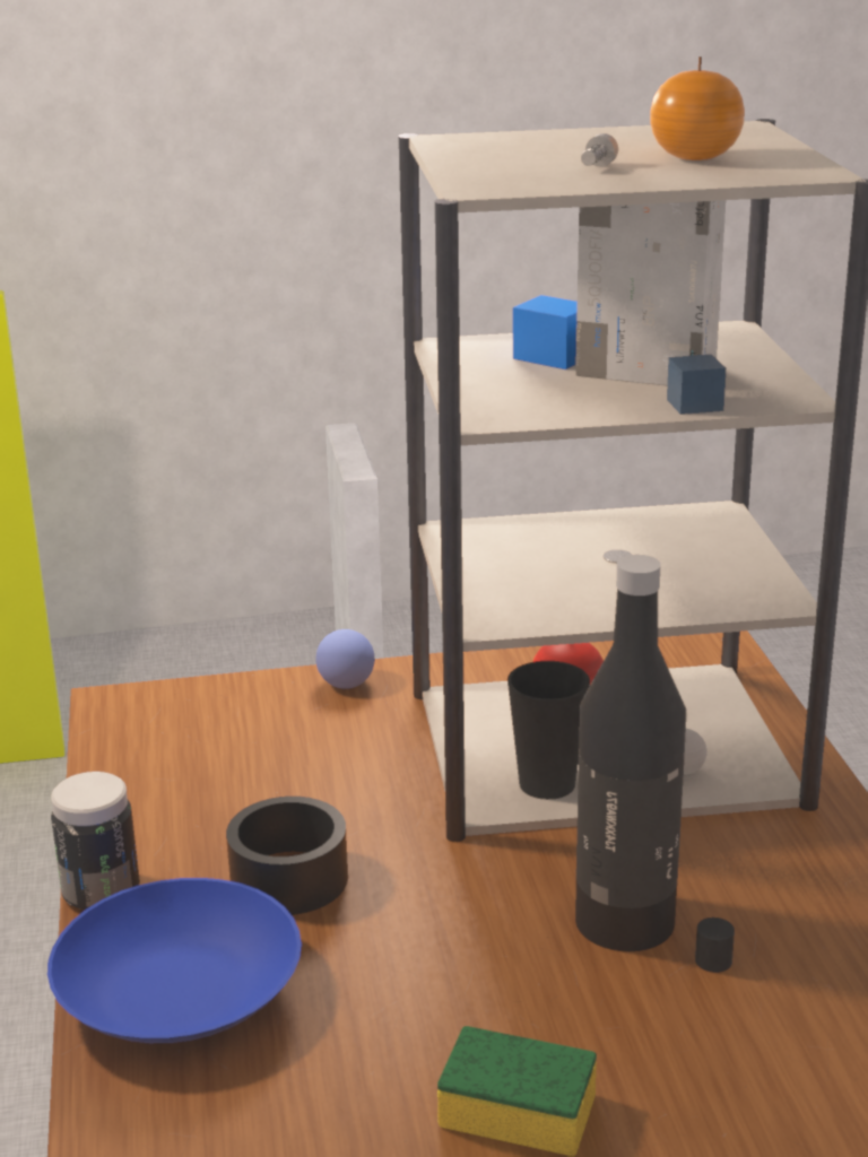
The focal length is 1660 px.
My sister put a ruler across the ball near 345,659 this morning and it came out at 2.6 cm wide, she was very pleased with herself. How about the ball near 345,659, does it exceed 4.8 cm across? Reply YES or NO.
NO
